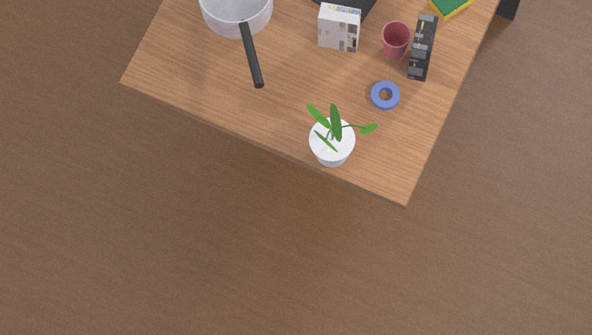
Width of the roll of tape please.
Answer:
0.06 m, roughly.
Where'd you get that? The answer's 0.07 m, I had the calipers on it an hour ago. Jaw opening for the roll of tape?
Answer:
Based on your figure, 0.07 m.
